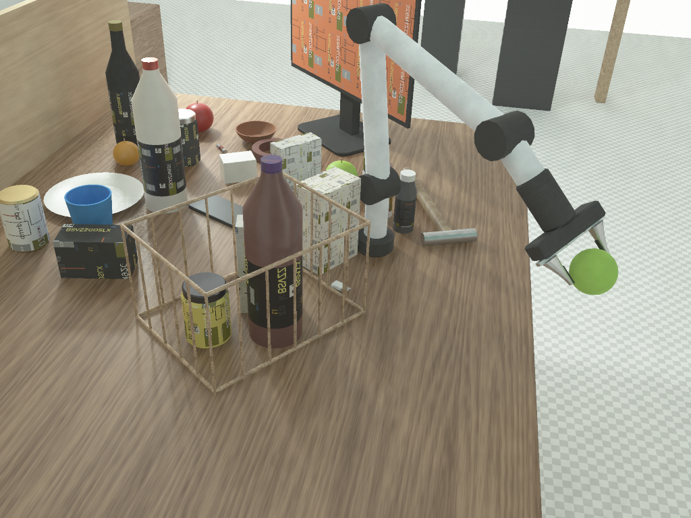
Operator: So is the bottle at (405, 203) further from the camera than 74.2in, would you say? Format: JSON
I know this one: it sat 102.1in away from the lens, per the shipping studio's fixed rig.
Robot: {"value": true}
